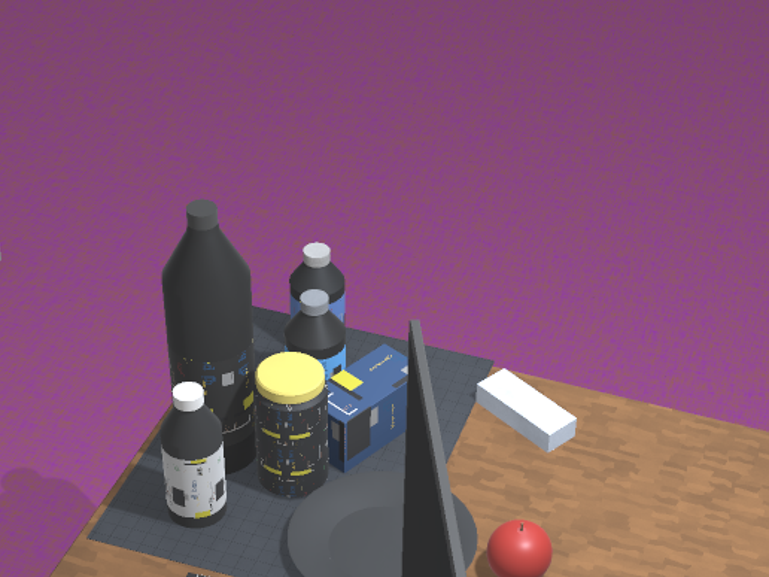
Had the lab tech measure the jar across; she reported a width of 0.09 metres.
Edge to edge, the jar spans 0.09 metres.
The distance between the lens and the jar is 2.12 metres.
